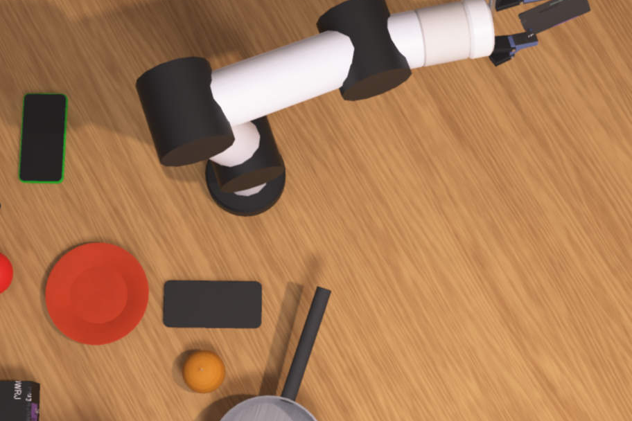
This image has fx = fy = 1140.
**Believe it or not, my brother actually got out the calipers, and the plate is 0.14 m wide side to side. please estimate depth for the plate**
The camera is 1.56 m from the plate.

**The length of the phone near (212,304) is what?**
It's 0.13 m long.

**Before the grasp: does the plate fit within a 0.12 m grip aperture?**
no

